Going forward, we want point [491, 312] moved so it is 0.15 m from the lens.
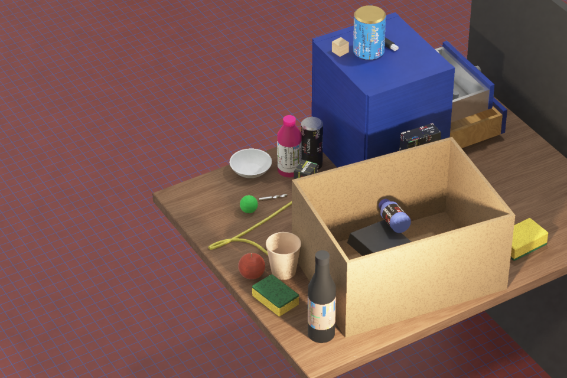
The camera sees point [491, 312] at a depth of 4.76 m.
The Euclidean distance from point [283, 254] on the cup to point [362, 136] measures 0.34 m.
